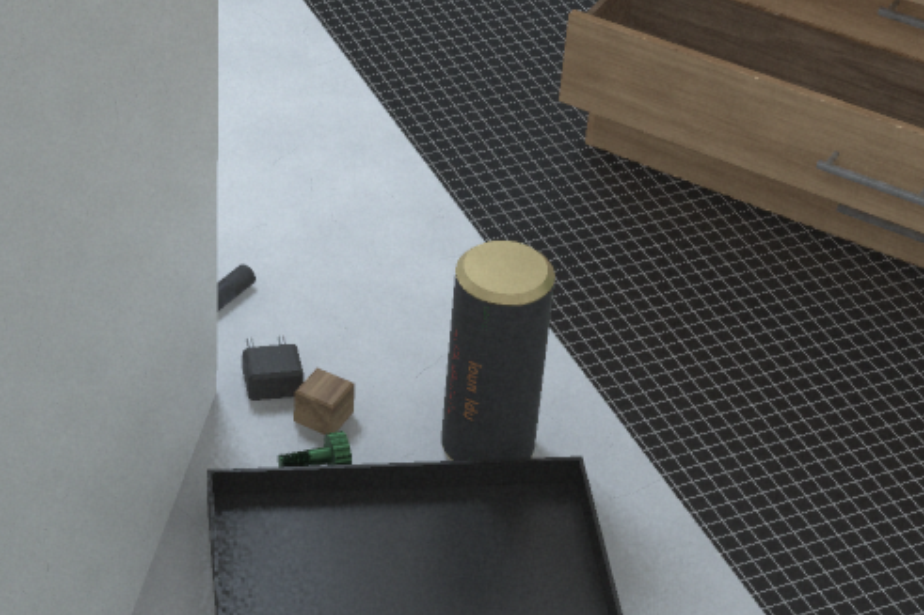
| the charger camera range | 1.37 meters |
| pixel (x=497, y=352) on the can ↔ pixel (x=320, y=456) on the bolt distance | 0.12 meters |
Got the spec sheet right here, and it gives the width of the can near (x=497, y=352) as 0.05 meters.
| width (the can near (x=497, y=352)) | 0.05 meters |
